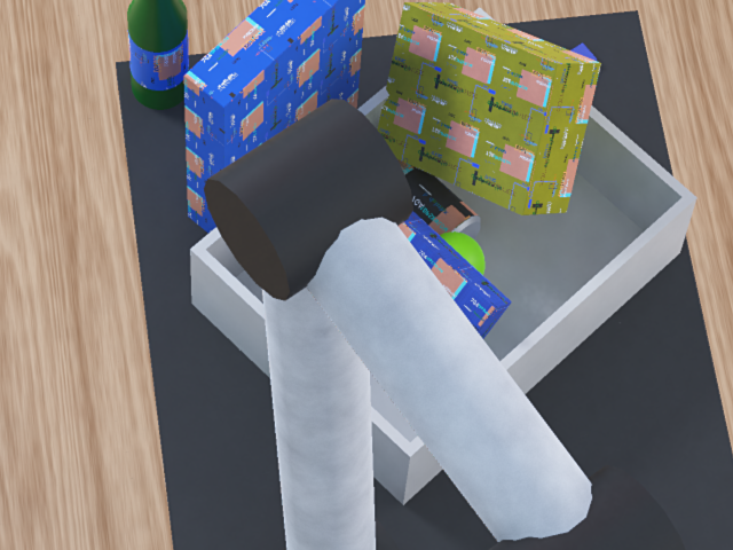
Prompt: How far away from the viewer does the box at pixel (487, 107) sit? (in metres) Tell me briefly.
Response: Approximately 2.75 meters.

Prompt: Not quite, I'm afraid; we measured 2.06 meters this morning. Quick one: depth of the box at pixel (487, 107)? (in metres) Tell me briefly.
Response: The camera is 2.06 meters from the box at pixel (487, 107).

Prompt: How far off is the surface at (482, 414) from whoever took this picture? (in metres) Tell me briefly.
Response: The camera is 1.52 meters from the surface at (482, 414).

